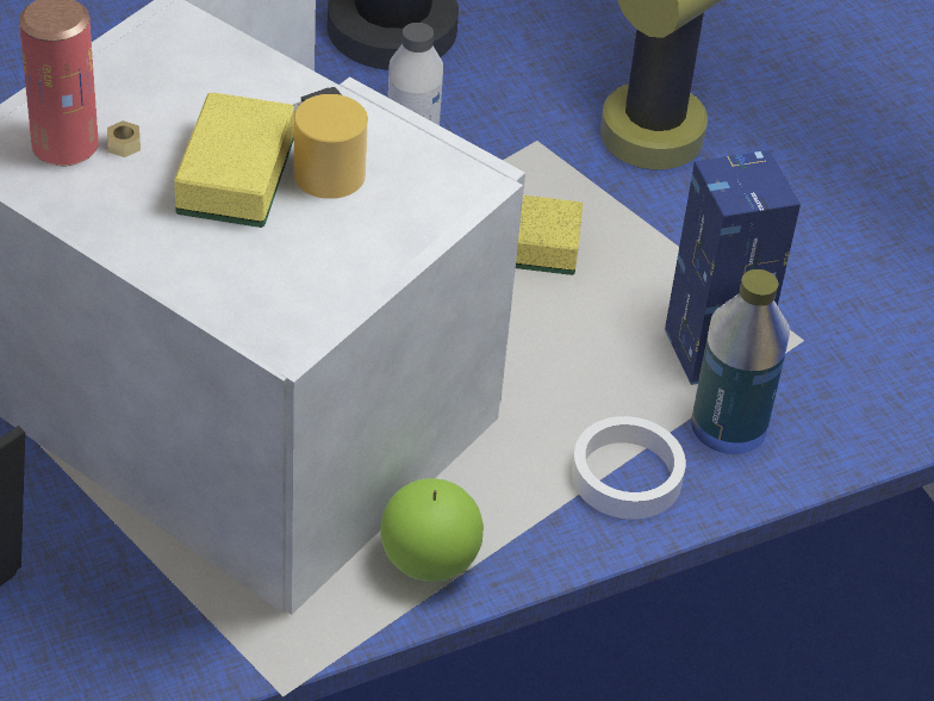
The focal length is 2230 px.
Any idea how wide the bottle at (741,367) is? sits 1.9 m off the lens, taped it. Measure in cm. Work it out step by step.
Depth = 190.0 cm (given)
Opposite edges: (704, 352), (781, 370)
Size in the image = √((781 - 704)² + (370 - 352)²) = 79 px
Actual size = depth × size in the image / focal length = 190.0 × 79 / 2230 = 6.7 cm
